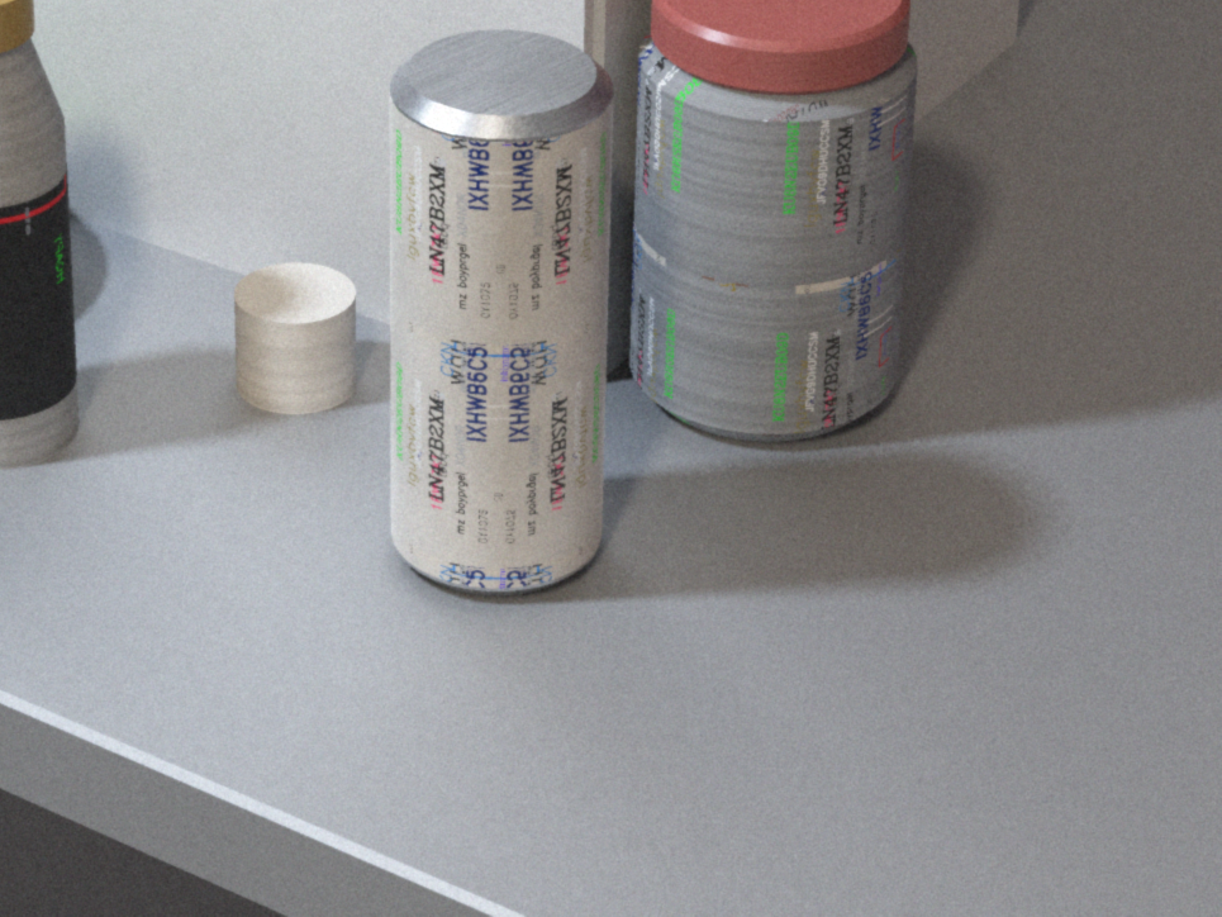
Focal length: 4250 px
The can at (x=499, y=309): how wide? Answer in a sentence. The width of the can at (x=499, y=309) is 52mm.
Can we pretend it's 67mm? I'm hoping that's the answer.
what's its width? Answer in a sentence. The physical width of the can at (x=499, y=309) comes out to 52mm.
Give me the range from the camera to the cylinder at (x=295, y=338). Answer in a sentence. Measured from the camera, the cylinder at (x=295, y=338) is 1117mm away.
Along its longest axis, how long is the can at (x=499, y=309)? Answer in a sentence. Along its longest axis, the can at (x=499, y=309) measures 140mm.
